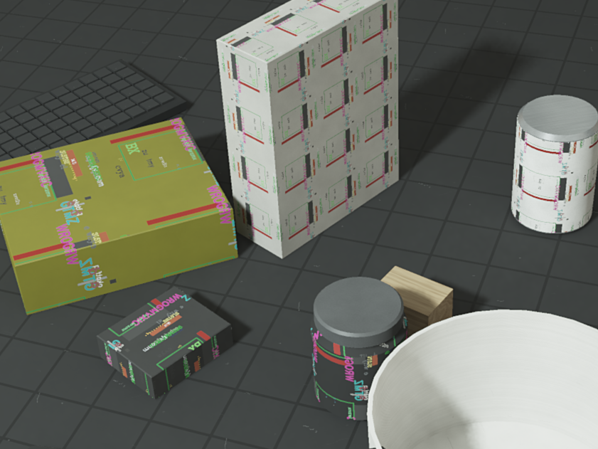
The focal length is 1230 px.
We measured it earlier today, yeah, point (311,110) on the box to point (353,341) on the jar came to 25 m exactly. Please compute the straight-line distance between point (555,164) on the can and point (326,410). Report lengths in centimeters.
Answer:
Around 31 cm
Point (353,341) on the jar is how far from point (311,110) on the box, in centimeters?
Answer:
25 m can't be right. It looks like about 25 cm.
